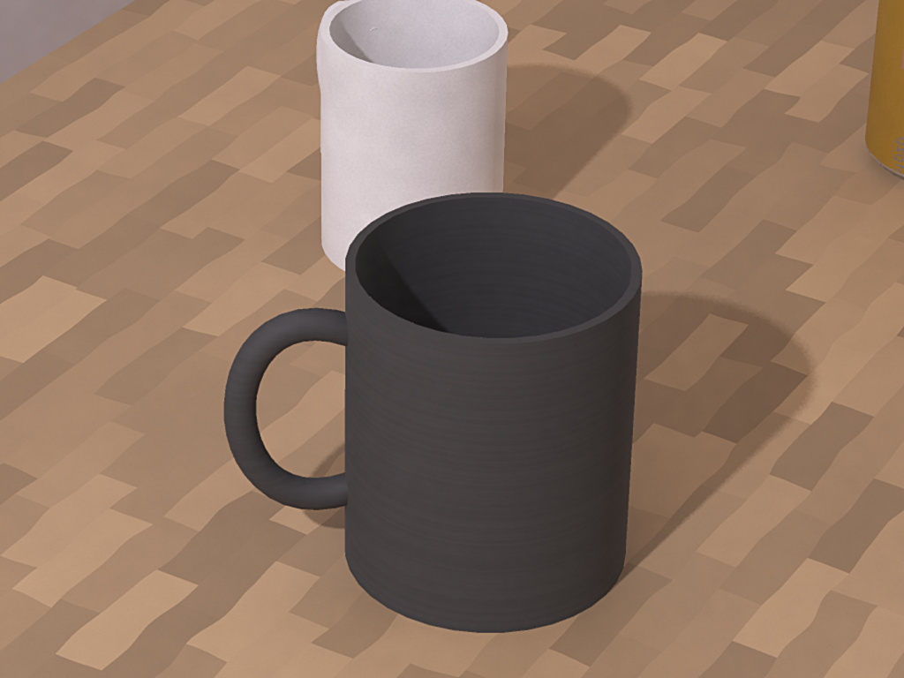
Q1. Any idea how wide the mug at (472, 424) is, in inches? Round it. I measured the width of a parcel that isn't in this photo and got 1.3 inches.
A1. 5 inches.

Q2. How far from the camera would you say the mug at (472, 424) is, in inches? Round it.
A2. 35 inches.

